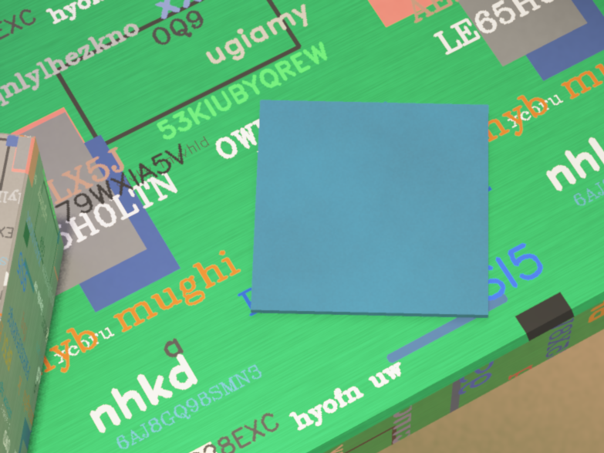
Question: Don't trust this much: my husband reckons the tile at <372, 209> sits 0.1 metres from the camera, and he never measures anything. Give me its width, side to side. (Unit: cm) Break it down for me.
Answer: Depth ~ 75.7 cm
Edge pixels: (255, 206), (487, 211)
Span in pixels = sqrt((487 - 255)**2 + (211 - 206)**2) = 232 px
Focal length ~ 2430 px
Real span = depth * span in pixels / focal length = 75.7 * 232 / 2430 = 7.2 cm
